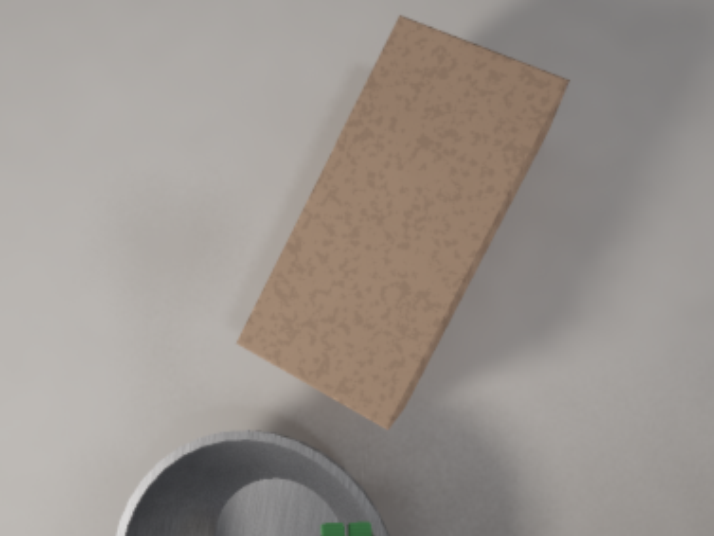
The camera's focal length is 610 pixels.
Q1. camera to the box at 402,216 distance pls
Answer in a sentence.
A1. Measured from the camera, the box at 402,216 is 7.1 inches away.

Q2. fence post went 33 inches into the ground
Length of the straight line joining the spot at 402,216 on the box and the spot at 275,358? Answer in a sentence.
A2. From the spot at 402,216 on the box to the spot at 275,358 it is 2.3 inches.

